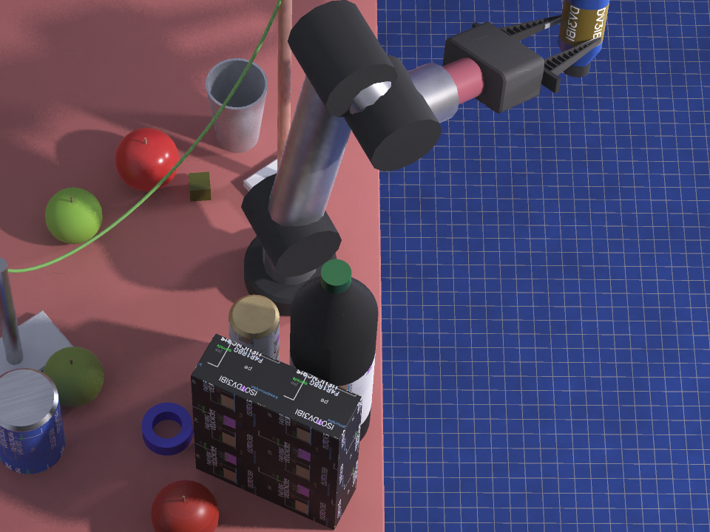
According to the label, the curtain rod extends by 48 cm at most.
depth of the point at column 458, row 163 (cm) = 375
